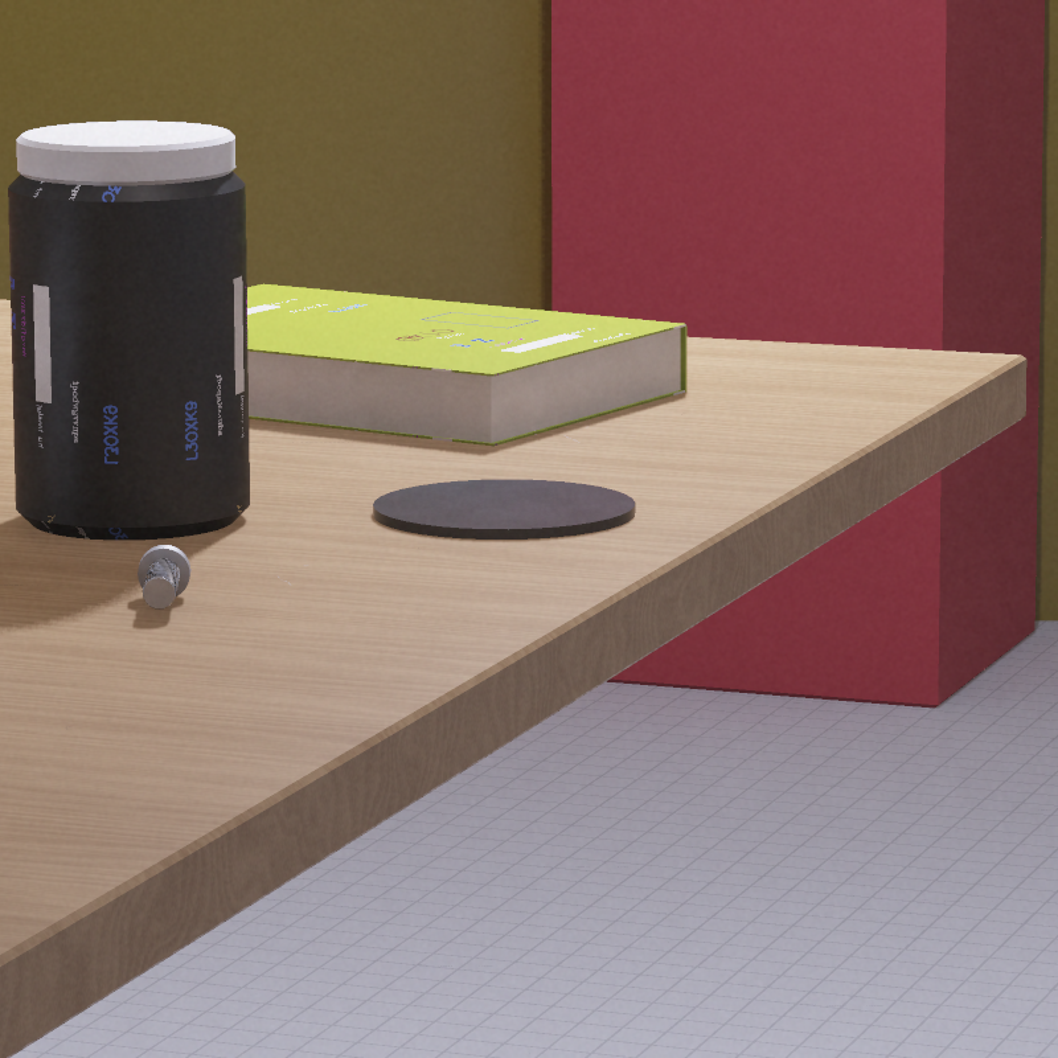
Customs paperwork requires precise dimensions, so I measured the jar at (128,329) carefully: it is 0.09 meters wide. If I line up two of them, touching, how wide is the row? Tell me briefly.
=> It works out to 0.18 meters.
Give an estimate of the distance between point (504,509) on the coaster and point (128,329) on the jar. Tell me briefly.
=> I get 0.17 meters.
